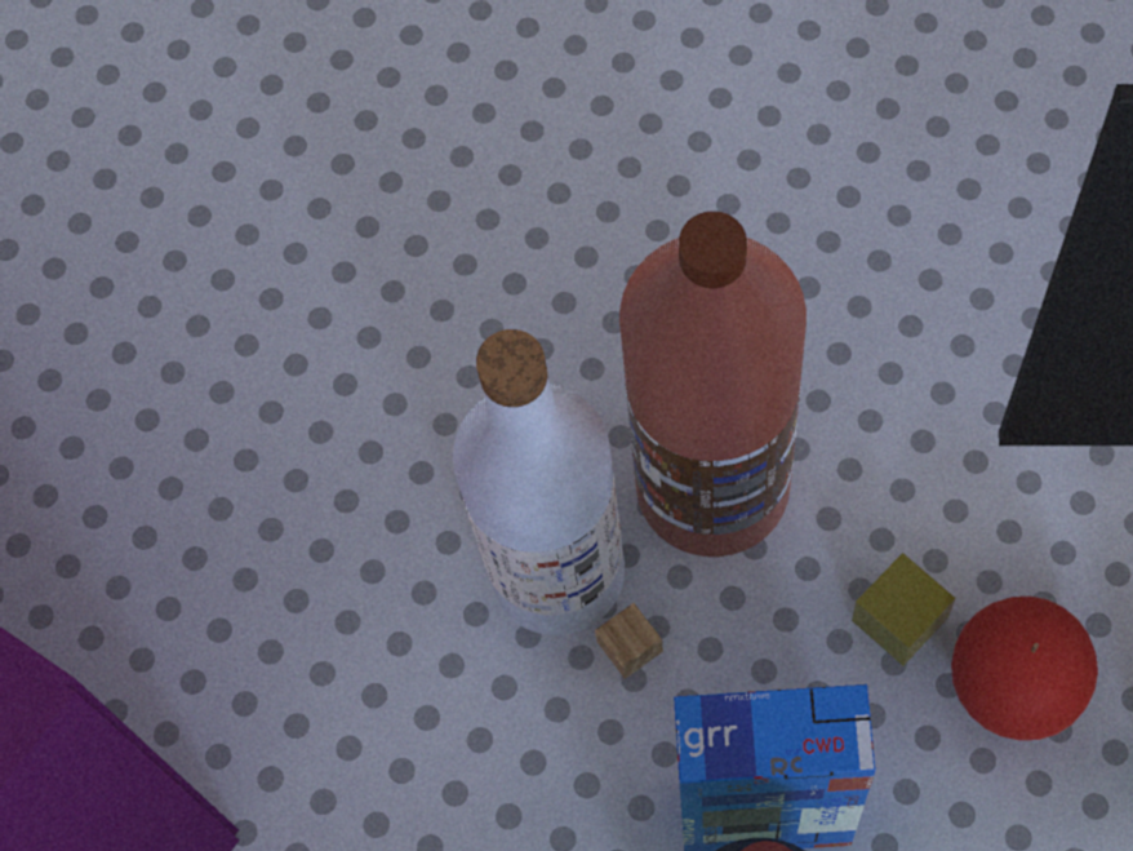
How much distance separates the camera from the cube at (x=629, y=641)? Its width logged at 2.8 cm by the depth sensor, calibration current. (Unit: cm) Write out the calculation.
Real span = 2.8 cm (as stated)
Edge pixels: (608, 655), (650, 625)
Span in pixels = √((650 − 608)² + (655 − 625)²) = 52 px
Focal length ≈ 2180 px
Depth = focal length × real span / span in pixels = 2180 × 2.8 / 52 = 117.4 cm
